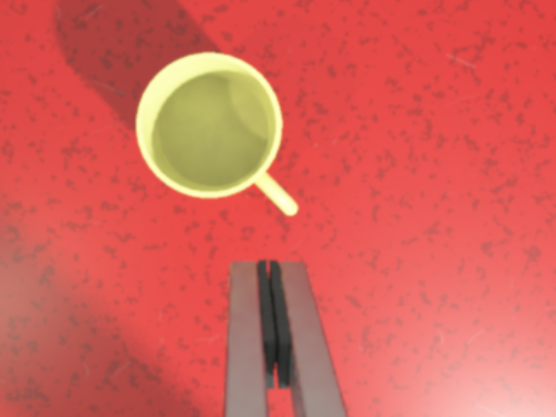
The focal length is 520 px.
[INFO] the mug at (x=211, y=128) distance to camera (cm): 39.2
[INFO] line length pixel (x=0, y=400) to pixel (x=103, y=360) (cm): 8.3
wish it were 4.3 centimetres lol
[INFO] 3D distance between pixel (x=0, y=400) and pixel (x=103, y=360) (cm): 8.3
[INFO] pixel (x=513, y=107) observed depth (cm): 41.4
